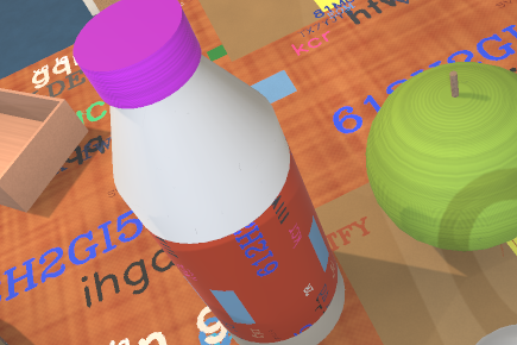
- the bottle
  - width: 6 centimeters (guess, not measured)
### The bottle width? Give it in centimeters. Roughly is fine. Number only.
5

